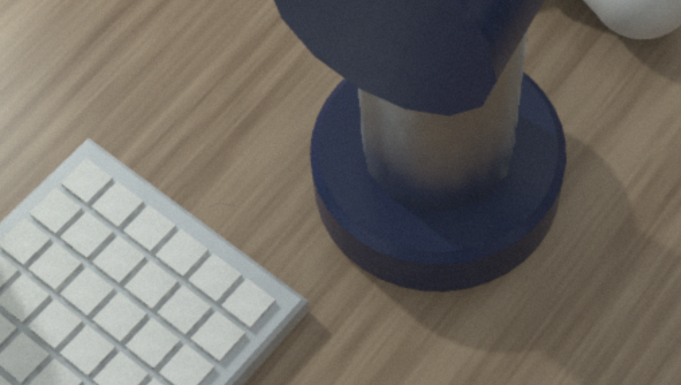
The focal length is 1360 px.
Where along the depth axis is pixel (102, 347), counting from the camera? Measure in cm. I'd estimate 56.4 cm.
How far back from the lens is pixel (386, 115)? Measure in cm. 51.4 cm.
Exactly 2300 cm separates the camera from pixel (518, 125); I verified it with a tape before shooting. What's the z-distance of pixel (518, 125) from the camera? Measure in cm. About 58.4 cm, going by the photo. Is 2300 cm a typo?
